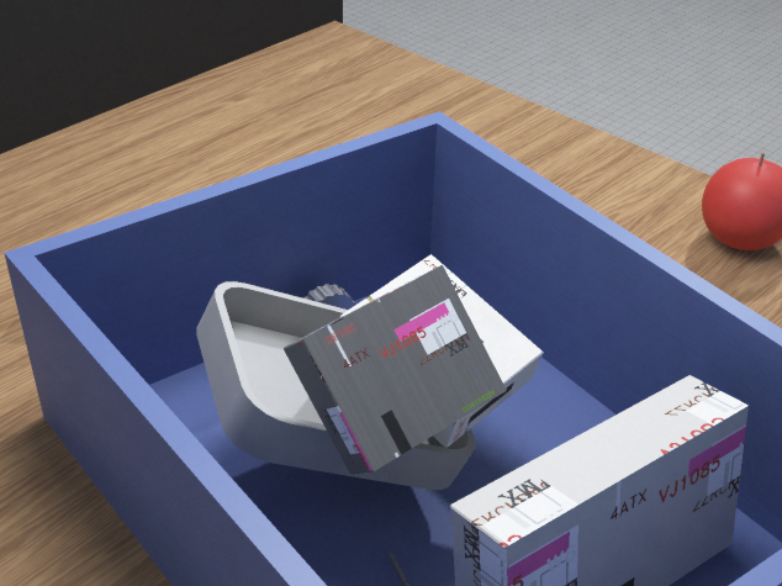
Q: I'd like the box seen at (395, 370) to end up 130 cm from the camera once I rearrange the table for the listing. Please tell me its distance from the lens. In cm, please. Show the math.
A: Physical size ≈ 8.9 cm
Opposite edges: (319, 414), (477, 330)
Size in pixels = √((477 − 319)² + (414 − 330)²) = 179 px
Focal length ≈ 1140 px
Depth = focal length × physical size / size in pixels = 1140 × 8.9 / 179 = 56.7 cm
